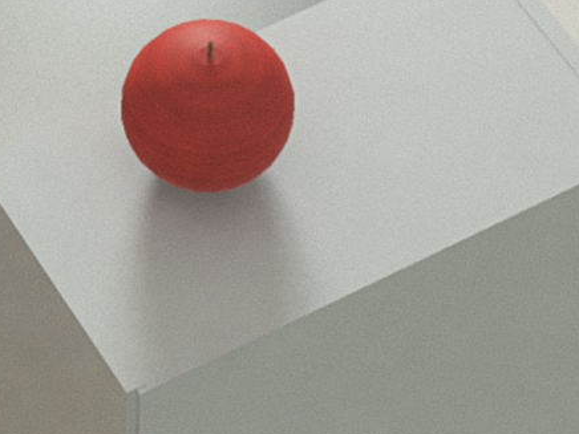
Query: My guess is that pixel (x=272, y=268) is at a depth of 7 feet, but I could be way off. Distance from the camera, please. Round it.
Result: Around 5 feet
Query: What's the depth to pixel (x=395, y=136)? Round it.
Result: Around 5 feet
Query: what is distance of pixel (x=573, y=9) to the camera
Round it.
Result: Around 12 feet
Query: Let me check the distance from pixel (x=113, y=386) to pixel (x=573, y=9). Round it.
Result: Around 7 feet
